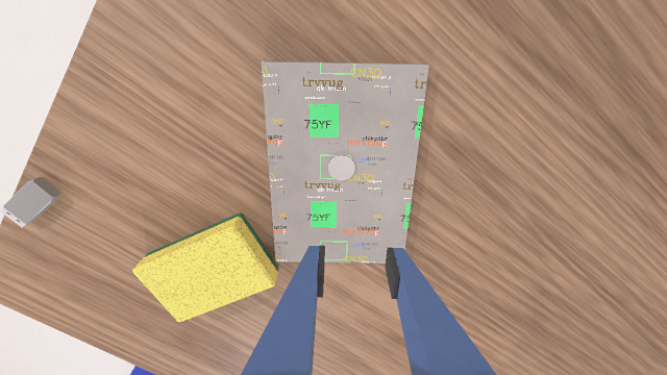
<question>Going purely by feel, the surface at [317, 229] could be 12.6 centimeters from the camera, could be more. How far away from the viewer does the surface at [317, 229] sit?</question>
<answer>28 centimeters.</answer>
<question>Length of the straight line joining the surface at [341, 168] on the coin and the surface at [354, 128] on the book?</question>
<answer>3.3 centimeters.</answer>
